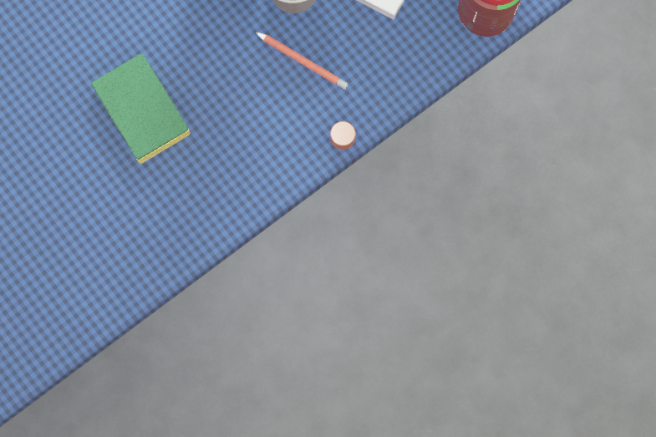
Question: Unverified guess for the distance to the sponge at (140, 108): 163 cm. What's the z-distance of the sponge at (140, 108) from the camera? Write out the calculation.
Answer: Real size ≈ 6.6 cm
Edges: (115, 123), (166, 92)
Size in pixels = √((166 - 115)² + (123 - 92)²) = 60 px
Focal length ≈ 1600 px
Distance from the camera = focal length × real size / size in pixels = 1600 × 6.6 / 60 = 176.0 cm
